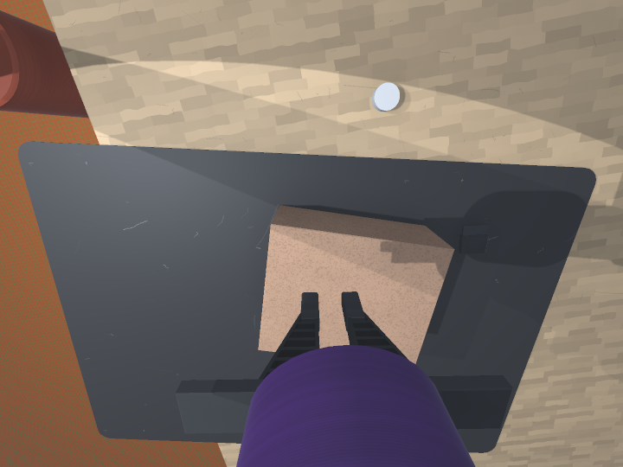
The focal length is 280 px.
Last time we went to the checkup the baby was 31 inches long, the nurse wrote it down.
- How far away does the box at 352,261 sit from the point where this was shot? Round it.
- Approximately 10 inches
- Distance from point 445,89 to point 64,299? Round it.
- Approximately 20 inches
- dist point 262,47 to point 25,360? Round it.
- Approximately 80 inches
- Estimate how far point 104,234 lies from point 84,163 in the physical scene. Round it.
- Approximately 3 inches
